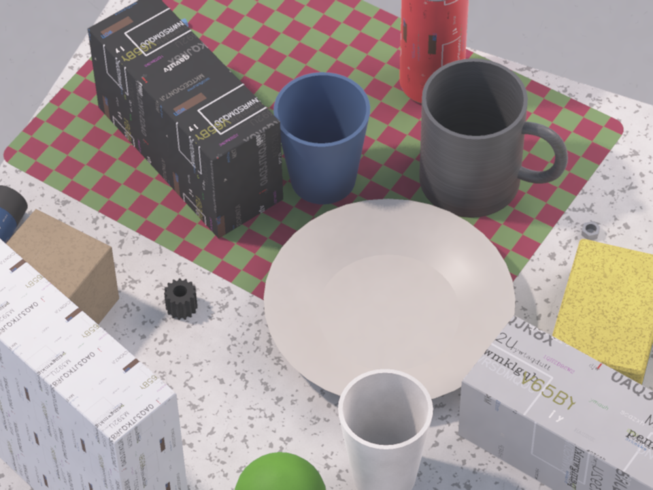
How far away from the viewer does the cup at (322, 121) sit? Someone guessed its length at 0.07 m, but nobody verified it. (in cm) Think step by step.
Real span ≈ 10.4 cm
Edges: (313, 73), (343, 198)
Apparent span = √((343 − 313)² + (198 − 73)²) = 129 px
Focal length ≈ 2310 px
Depth = focal length × real span / apparent span = 2310 × 10.4 / 129 = 186.2 cm
